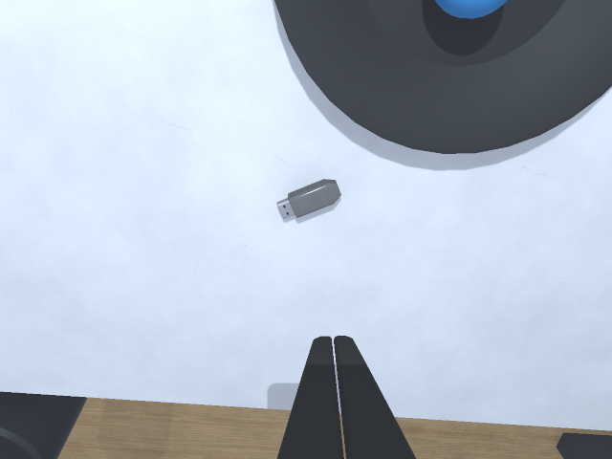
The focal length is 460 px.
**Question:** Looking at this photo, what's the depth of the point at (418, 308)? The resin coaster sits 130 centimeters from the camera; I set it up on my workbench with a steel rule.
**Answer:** about 30.9 centimeters

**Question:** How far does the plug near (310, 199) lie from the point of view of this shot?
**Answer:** about 25.9 centimeters

